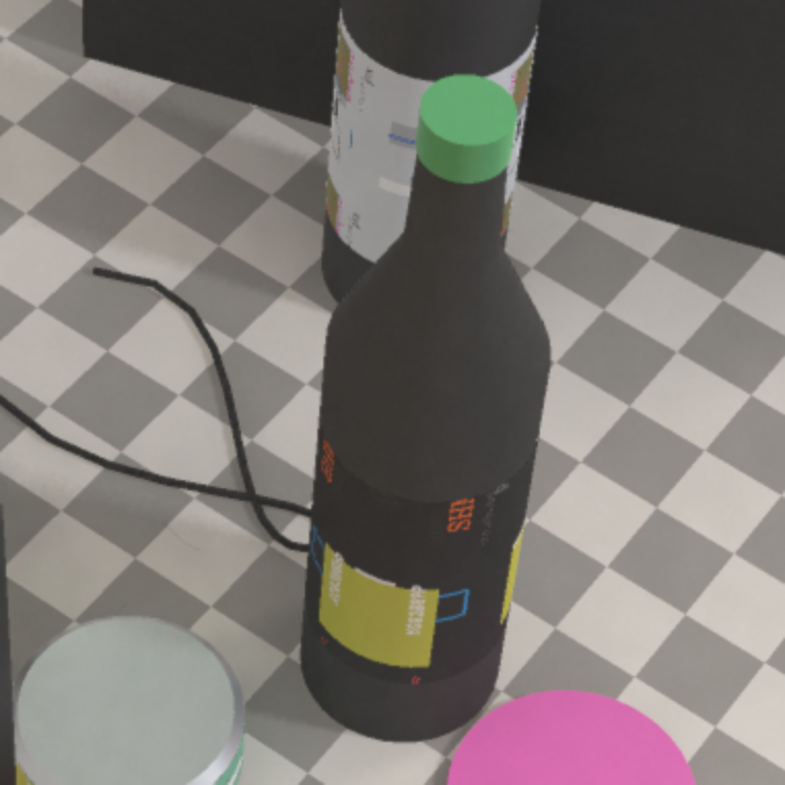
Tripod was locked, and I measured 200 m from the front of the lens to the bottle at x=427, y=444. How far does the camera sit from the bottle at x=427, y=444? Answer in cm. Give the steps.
200 m can't be right, so I'll go by the picture.
Actual span ≈ 7.4 cm
Edge pixels: (322, 395), (541, 422)
Apparent span = √((541 − 322)² + (422 − 395)²) = 221 px
Focal length ≈ 3110 px
Depth = focal length × actual span ÷ apparent span = 3110 × 7.4 ÷ 221 = 104.1 cm
